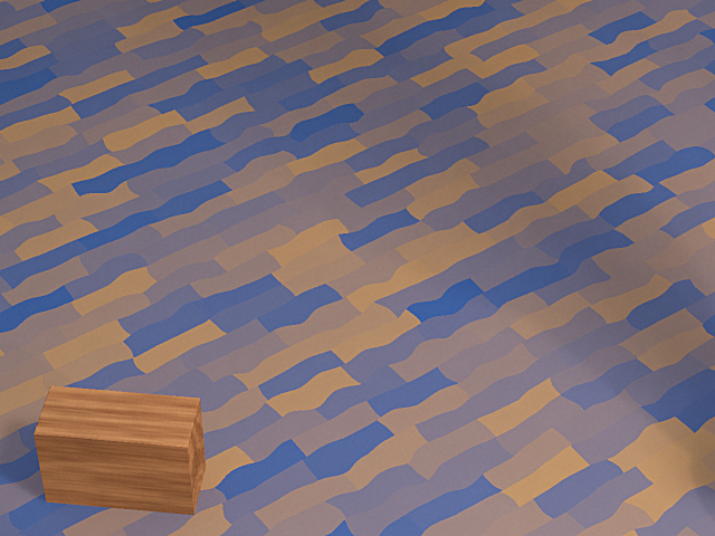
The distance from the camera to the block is 89.6 cm.
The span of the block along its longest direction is 9.1 cm.
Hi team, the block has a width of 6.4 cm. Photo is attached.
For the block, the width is 6.4 cm.
